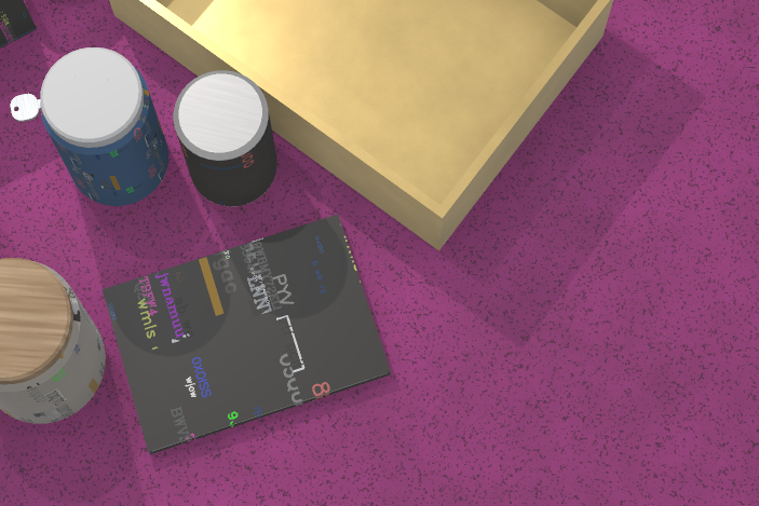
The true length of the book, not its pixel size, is 0.18 meters.
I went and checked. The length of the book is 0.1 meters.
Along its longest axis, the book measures 0.1 meters.
